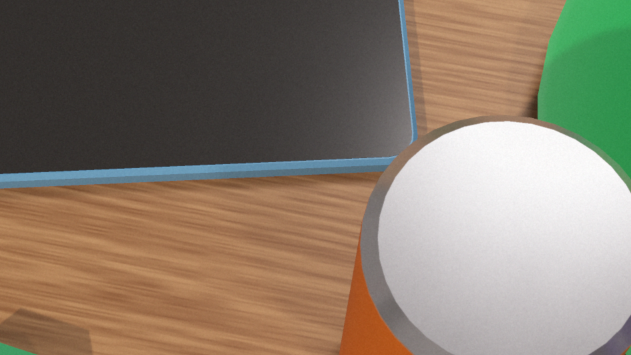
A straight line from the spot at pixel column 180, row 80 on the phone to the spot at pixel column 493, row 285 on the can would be 17.1 centimetres long.
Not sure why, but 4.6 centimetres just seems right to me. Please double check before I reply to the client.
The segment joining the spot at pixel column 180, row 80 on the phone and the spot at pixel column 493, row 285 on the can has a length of 17.1 centimetres.
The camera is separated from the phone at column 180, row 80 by 52 centimetres.
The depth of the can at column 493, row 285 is 38.4 centimetres.
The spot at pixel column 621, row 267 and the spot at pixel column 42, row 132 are 20.6 centimetres apart.
